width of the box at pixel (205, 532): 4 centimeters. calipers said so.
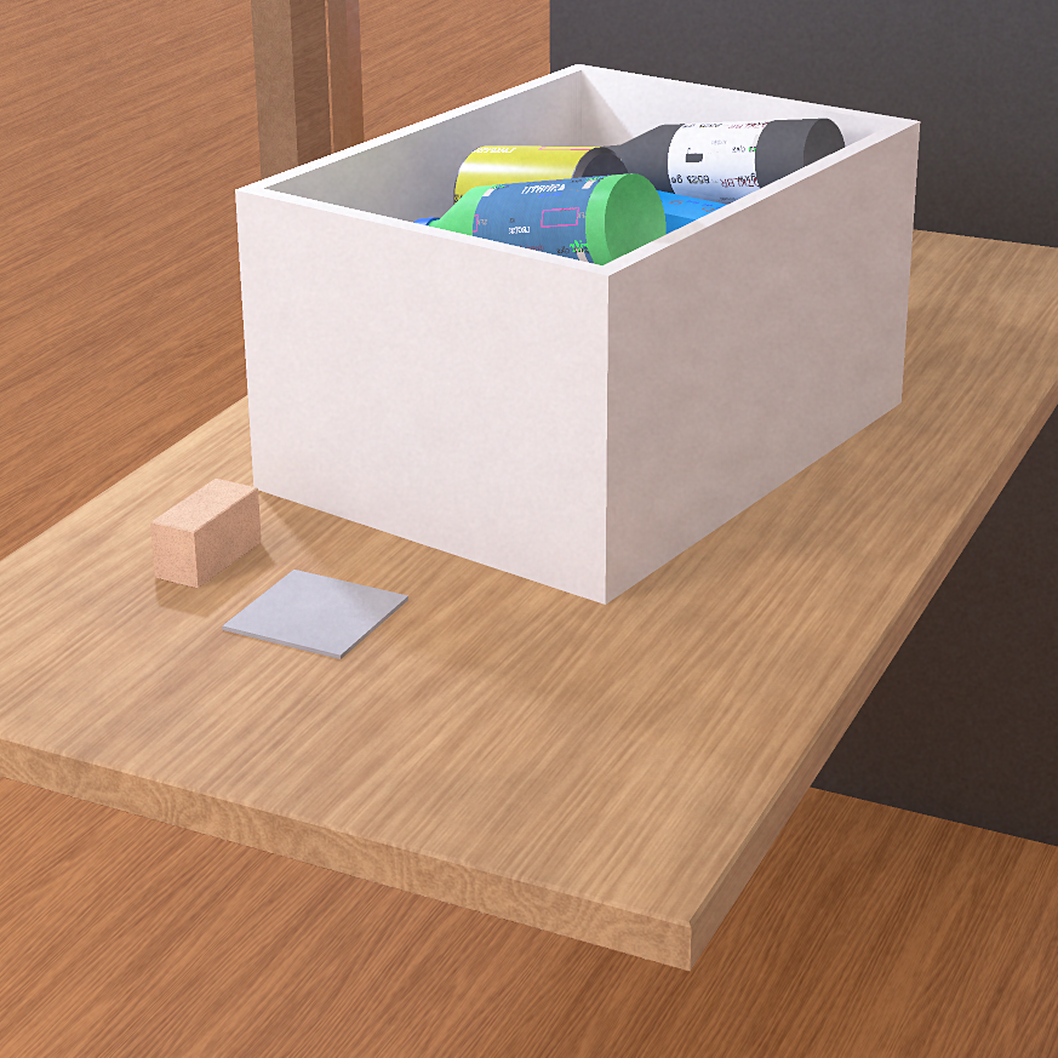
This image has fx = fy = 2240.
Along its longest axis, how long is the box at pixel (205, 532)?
7 centimeters

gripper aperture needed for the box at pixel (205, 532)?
4 centimeters

